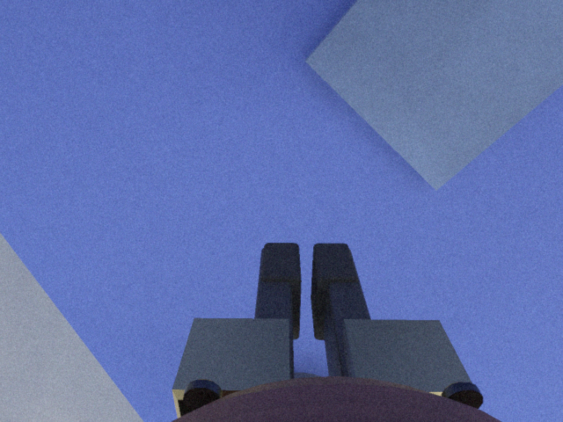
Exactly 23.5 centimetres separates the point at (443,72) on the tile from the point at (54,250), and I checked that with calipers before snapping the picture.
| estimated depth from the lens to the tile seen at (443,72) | 16.5 centimetres. |
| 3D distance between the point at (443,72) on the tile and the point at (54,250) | 23.5 centimetres. |
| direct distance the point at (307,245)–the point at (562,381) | 21.8 centimetres. |
